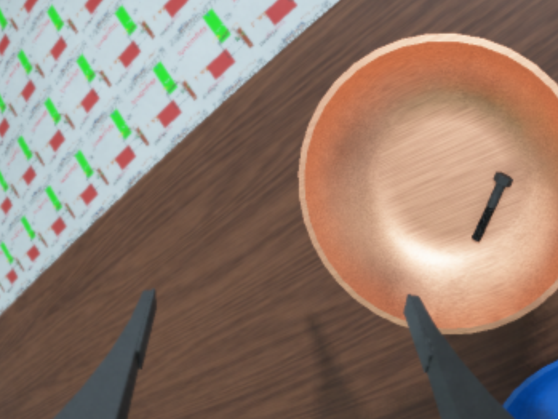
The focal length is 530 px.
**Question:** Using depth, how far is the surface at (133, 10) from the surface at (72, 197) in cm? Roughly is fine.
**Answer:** approximately 60 centimeters

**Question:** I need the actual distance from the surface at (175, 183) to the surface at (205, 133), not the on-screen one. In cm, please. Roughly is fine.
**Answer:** approximately 4 centimeters

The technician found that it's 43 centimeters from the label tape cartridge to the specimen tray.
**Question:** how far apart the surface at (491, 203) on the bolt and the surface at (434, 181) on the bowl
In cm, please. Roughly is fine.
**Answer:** approximately 3 centimeters

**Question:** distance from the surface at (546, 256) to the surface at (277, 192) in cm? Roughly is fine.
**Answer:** approximately 14 centimeters

